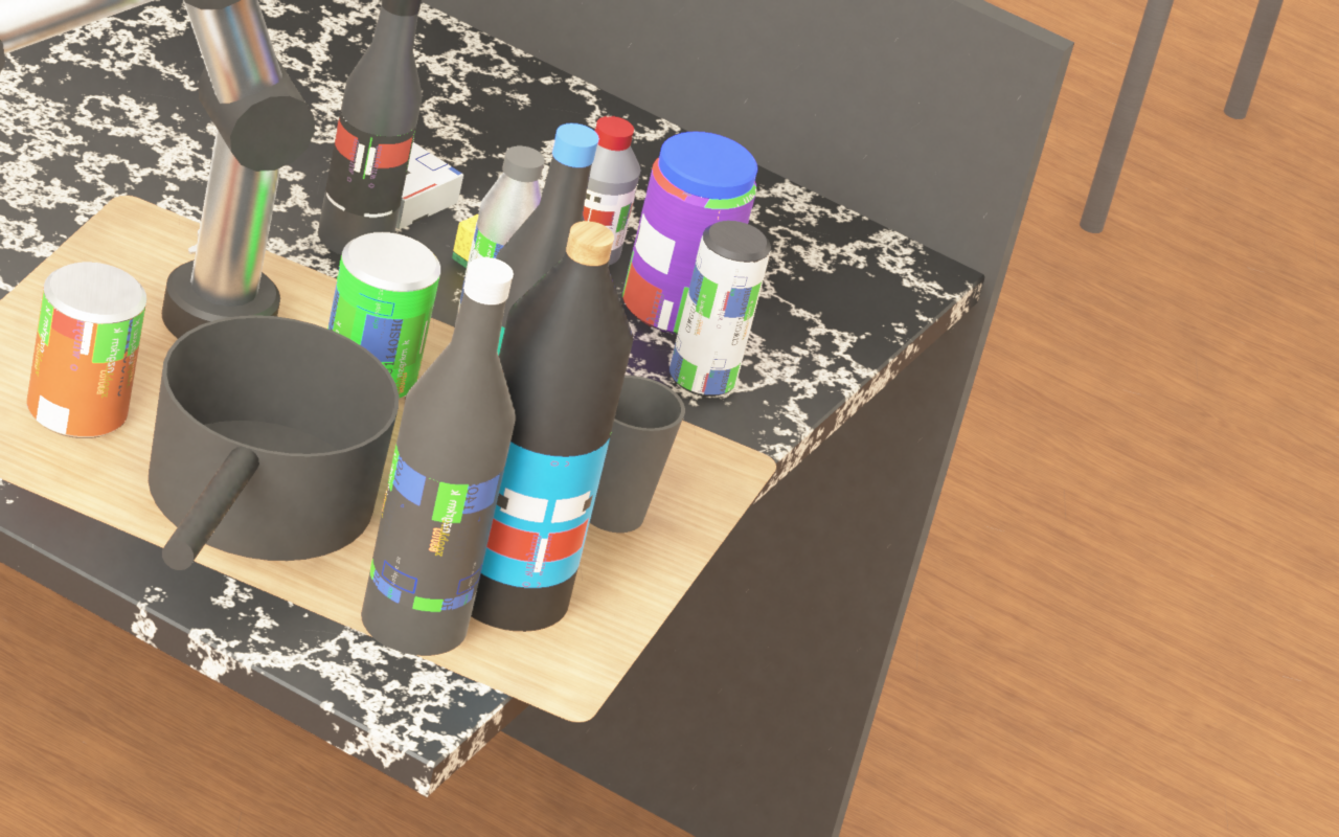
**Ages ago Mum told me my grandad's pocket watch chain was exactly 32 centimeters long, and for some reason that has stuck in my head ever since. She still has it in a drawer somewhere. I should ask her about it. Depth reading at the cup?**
322 centimeters

